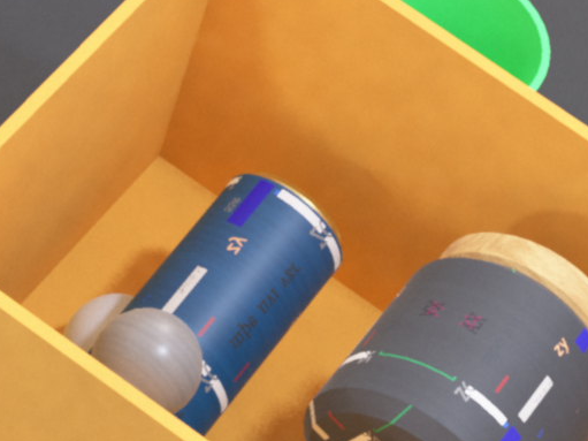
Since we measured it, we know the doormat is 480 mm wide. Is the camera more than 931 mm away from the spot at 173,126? Yes.
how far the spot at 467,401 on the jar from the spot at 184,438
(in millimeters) I get 105 mm.
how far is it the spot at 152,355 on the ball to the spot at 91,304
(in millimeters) I get 110 mm.
